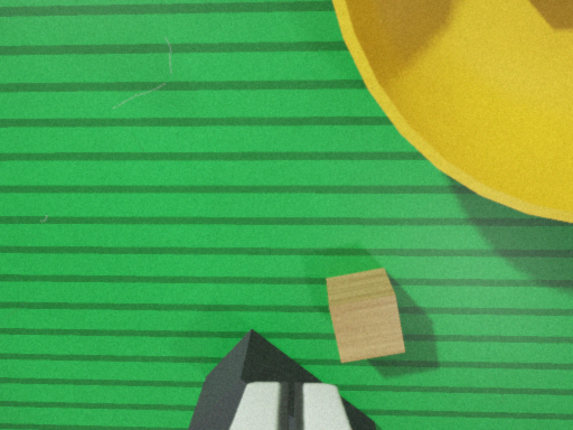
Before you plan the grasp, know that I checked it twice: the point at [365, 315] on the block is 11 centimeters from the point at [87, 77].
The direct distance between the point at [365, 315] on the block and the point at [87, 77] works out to 11 centimeters.
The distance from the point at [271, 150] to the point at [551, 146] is 8 centimeters.
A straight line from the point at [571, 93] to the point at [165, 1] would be 12 centimeters long.
